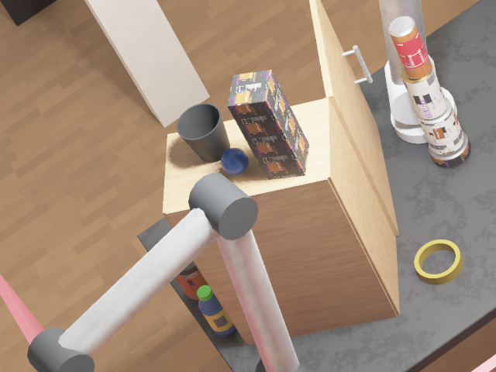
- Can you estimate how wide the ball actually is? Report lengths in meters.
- 0.05m.
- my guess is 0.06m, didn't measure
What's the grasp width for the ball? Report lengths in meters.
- 0.05m.
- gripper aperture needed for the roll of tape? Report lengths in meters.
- 0.09m.
